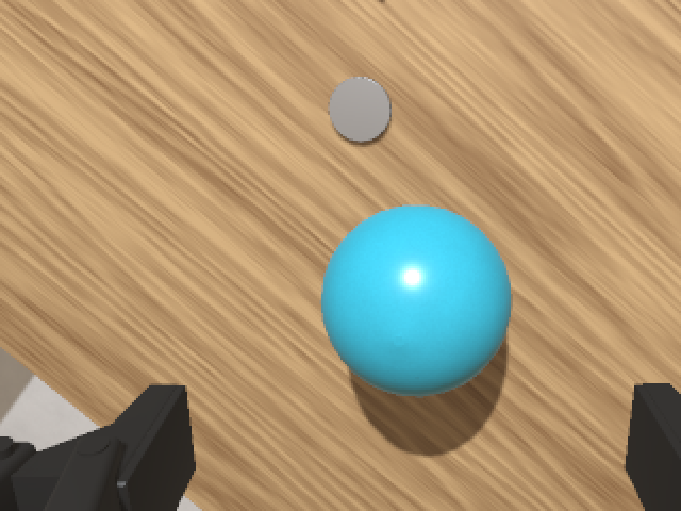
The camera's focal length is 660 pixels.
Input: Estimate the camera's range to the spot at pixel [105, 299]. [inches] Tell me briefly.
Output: Roughly 10.4 in.
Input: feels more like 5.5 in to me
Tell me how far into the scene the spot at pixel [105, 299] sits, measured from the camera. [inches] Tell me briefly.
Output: 10.4 in from the camera.
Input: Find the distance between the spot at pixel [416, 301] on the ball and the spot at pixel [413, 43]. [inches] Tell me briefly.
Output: Somewhere around 3.3 in.
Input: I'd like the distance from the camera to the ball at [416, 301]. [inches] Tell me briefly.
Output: Around 6.7 in.
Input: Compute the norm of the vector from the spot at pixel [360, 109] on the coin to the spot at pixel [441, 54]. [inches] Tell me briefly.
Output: 1.2 in or so.
